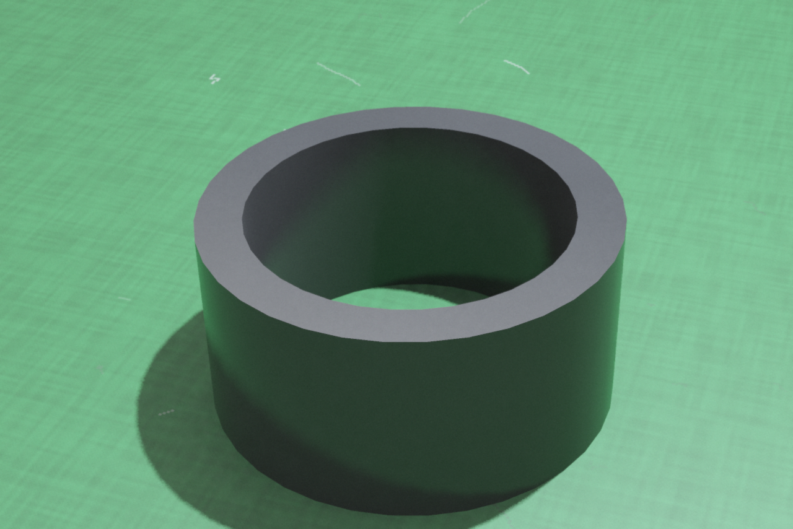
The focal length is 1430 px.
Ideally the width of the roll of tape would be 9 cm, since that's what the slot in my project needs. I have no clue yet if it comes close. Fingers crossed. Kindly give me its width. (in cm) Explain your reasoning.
Depth: about 31.8 cm
Edge pixels: (203, 310), (619, 310)
Apparent span = 619 - 203 = 416 px
True span = depth * apparent span / focal length = 31.8 * 416 / 1430 = 9.3 cm
